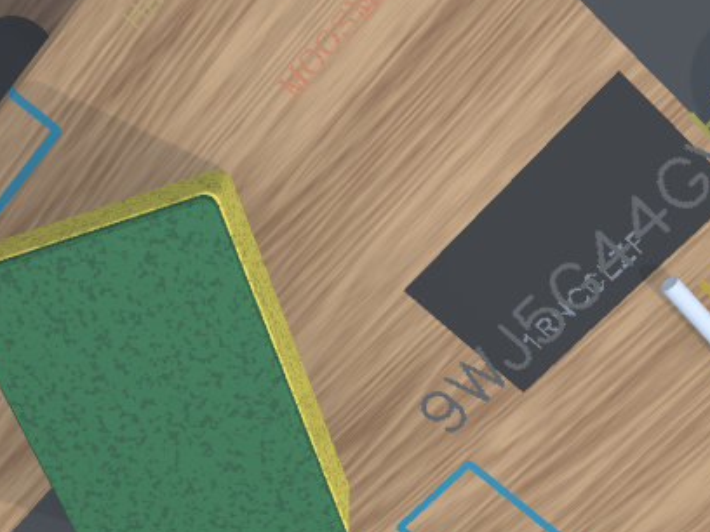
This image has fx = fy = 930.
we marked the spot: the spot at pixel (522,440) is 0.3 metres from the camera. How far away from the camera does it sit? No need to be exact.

0.3 metres

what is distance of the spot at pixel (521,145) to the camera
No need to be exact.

Roughly 0.27 metres

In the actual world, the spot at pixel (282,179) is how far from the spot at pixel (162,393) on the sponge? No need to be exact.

Roughly 0.07 metres

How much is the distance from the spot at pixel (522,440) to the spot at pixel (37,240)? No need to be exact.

Roughly 0.16 metres

